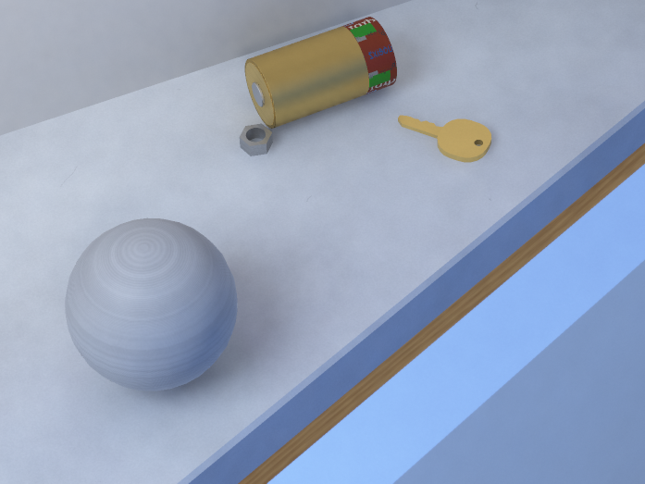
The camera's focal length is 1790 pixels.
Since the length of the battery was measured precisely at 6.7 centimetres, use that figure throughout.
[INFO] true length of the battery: 6.7 centimetres.
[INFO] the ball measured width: 6.6 centimetres.
